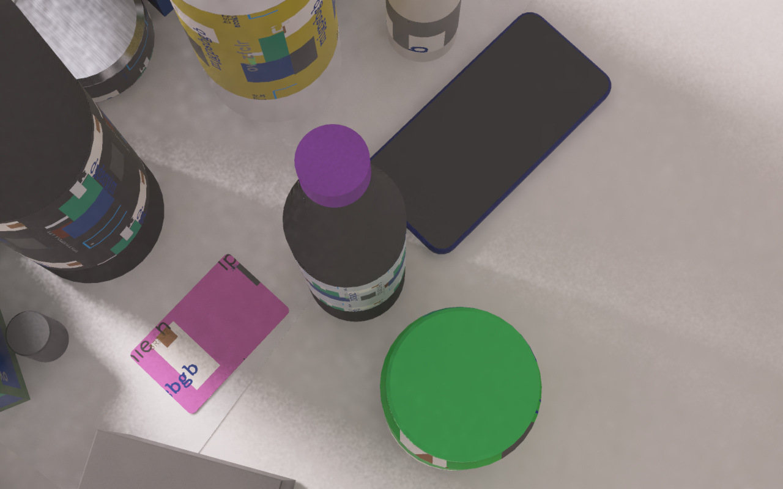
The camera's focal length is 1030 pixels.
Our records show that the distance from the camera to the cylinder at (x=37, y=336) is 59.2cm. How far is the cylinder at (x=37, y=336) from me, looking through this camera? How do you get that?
Distance from the camera = 59.2 cm (as stated)
No estimate is needed, so the answer is 59.2 cm.
